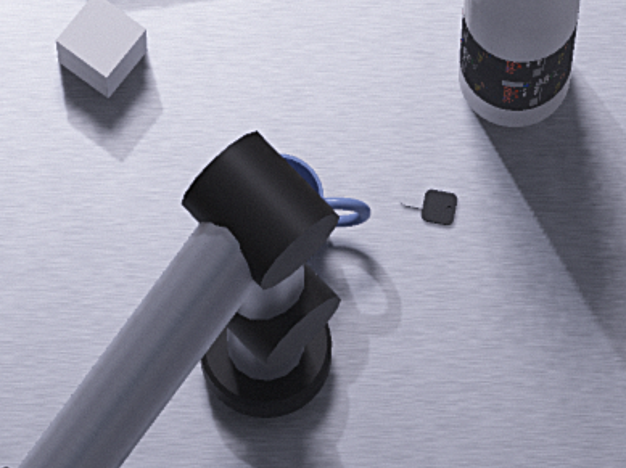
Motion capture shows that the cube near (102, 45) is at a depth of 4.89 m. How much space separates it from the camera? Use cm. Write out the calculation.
Depth = 489.0 cm (given)
So the depth is 489.0 cm.
